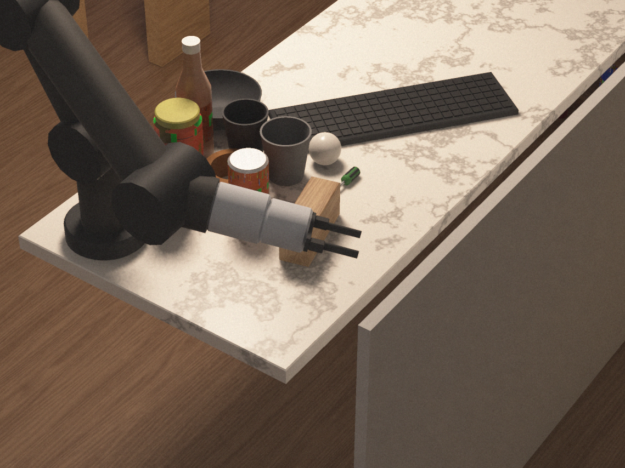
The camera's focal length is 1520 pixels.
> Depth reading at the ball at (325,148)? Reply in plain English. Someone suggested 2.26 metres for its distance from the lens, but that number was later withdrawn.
I'd say 2.6 metres.
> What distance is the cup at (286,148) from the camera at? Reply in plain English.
Roughly 2.53 metres.
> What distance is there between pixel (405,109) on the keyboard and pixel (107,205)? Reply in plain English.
Somewhere around 0.63 metres.
